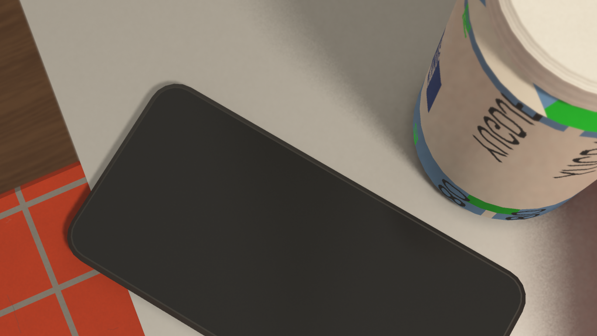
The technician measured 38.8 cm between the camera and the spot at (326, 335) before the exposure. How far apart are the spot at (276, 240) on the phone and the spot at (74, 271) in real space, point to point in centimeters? 7.8 cm
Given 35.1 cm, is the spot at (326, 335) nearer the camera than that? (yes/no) No
